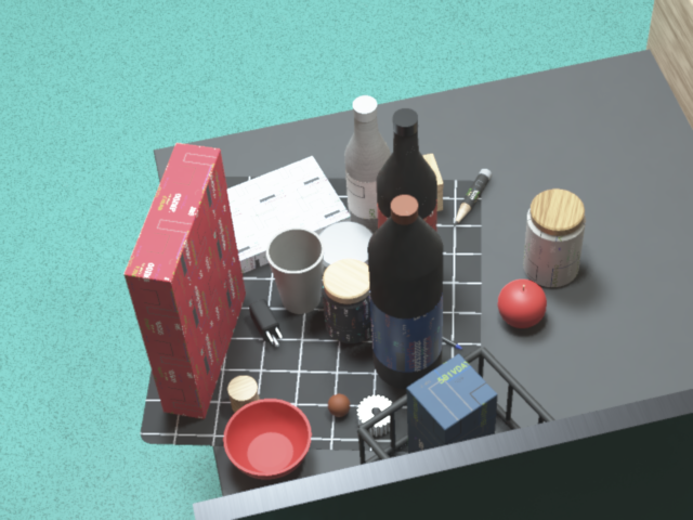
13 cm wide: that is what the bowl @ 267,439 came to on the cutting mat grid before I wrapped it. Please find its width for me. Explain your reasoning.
Real size = 13.0 cm (your figure)
There's nothing to calculate: the width is 13.0 cm.
